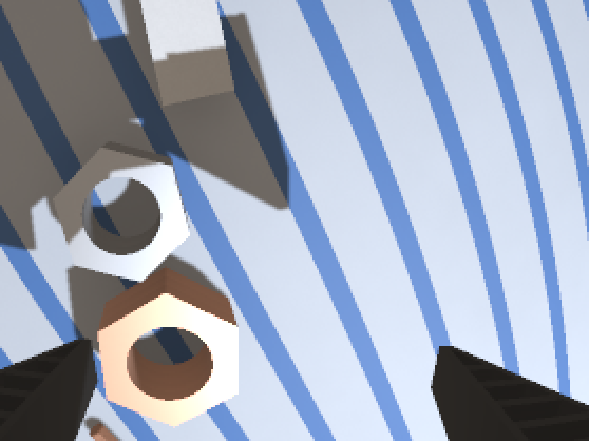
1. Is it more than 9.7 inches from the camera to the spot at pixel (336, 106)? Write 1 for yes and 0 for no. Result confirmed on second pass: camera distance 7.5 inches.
0
